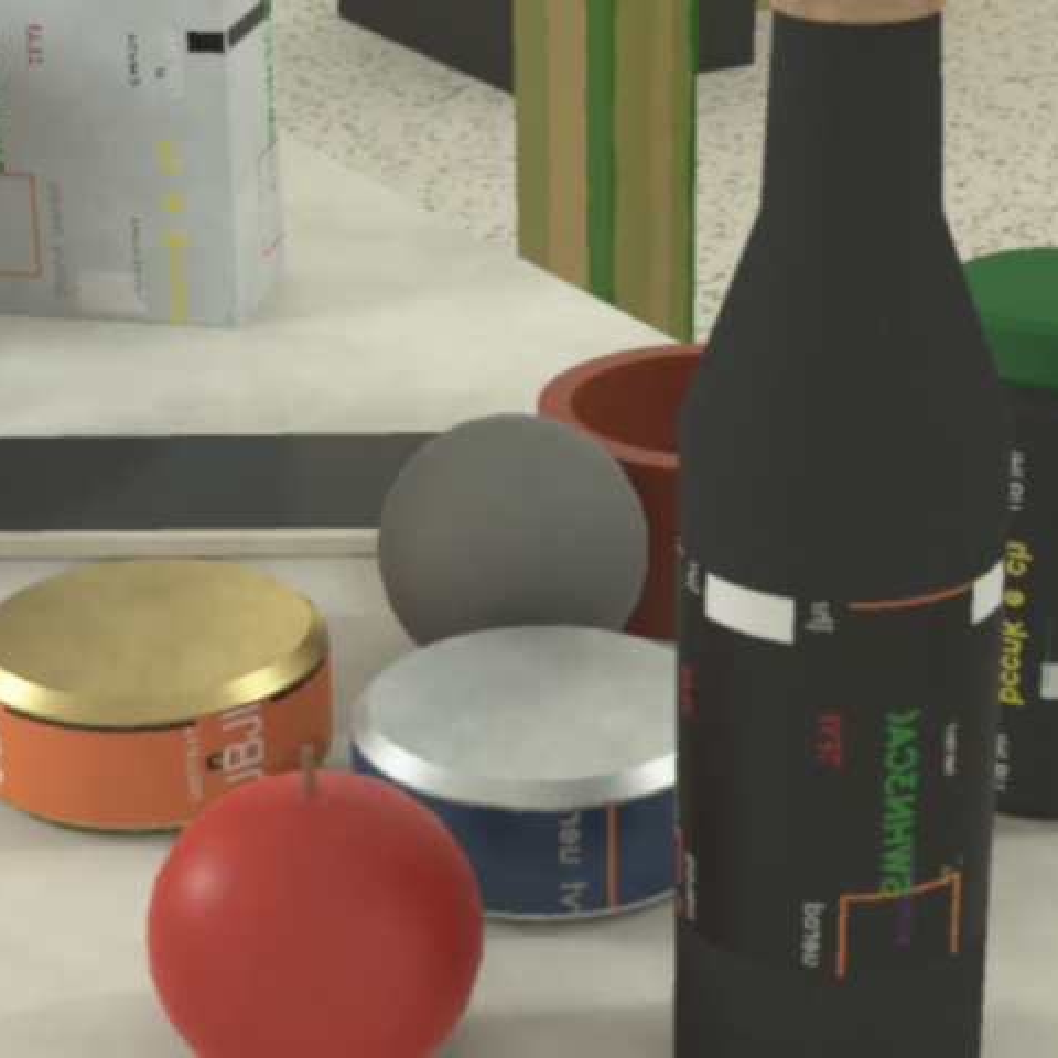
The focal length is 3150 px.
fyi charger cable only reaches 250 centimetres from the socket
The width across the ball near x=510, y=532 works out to 6.4 centimetres.
